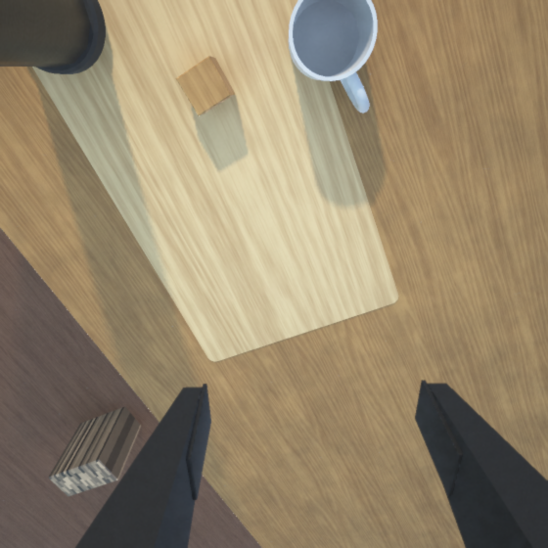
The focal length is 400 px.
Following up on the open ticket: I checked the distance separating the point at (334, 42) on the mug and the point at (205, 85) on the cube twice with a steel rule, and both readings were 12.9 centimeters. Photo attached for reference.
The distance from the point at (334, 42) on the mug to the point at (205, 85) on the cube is 12.9 centimeters.
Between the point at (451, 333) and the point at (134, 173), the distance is 44.1 centimeters.
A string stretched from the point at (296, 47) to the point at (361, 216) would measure 18.7 centimeters.
